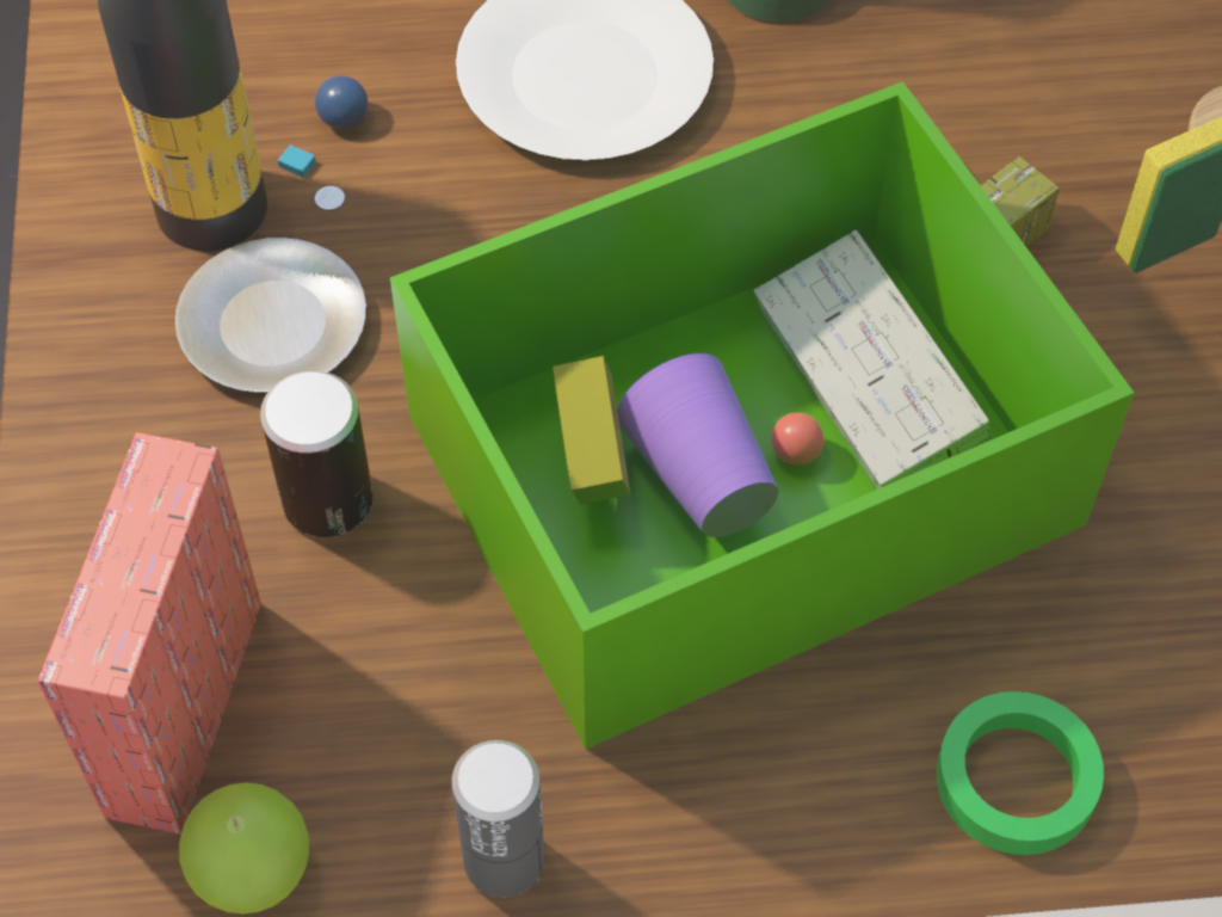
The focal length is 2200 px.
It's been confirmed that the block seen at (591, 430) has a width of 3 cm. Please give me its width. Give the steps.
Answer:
Actual size = 3.0 cm (your figure)
No estimate is needed, so the answer is 3.0 cm.
